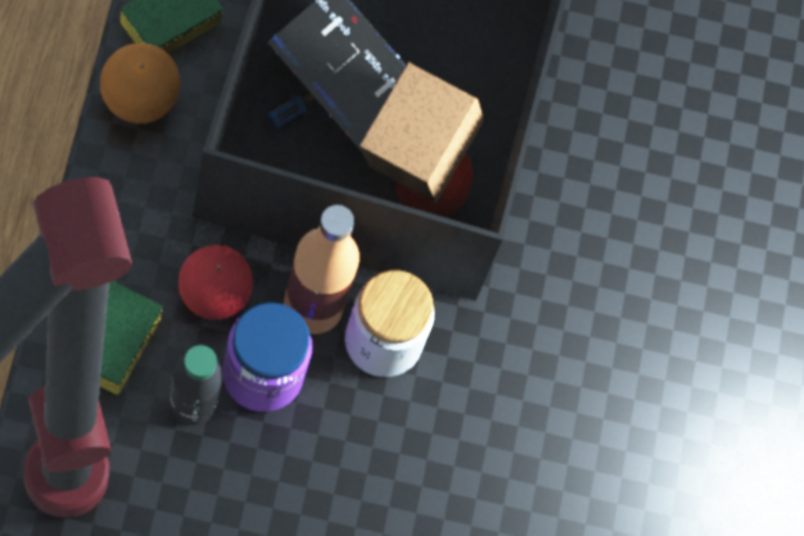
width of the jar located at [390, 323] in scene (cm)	7
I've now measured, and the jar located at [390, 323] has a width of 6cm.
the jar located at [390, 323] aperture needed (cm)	6
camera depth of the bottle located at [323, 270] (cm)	214
